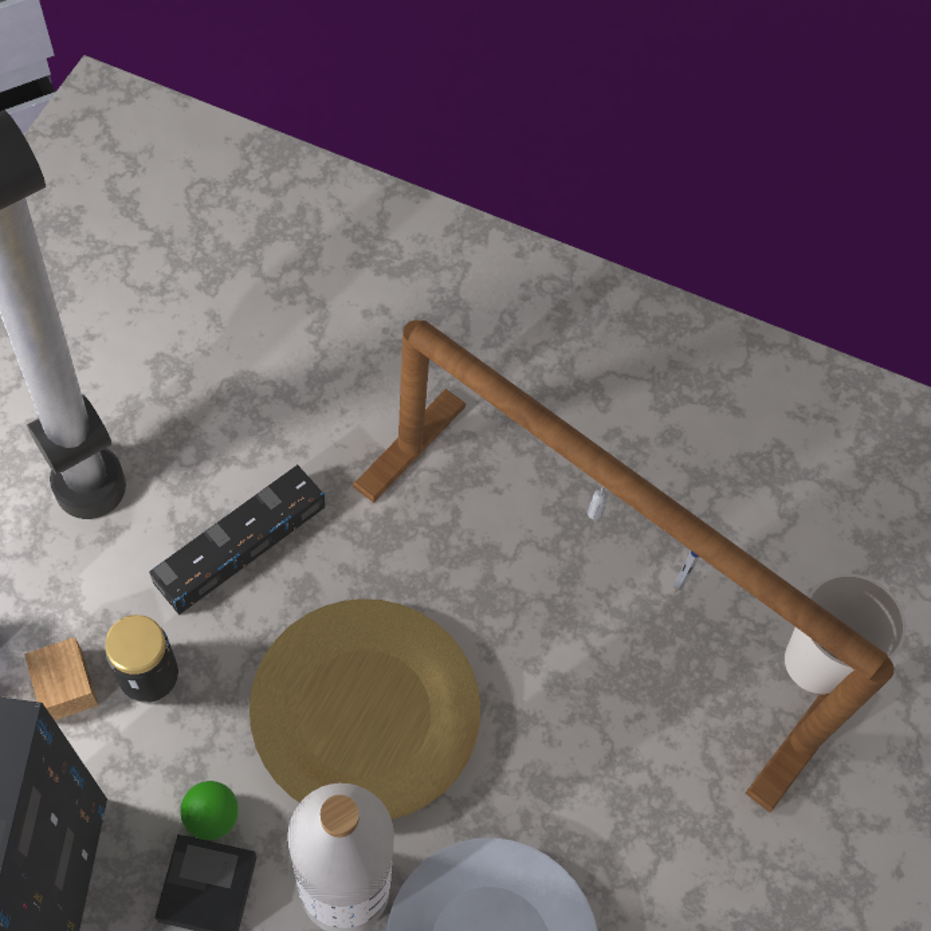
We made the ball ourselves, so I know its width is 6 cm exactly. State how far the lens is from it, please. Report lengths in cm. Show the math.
Real span = 6.0 cm (given)
Edge pixels: (180, 810), (238, 810)
Apparent span = 238 - 180 = 58 px
Focal length ≈ 1420 px
Depth = focal length × real span / apparent span = 1420 × 6.0 / 58 = 146.9 cm
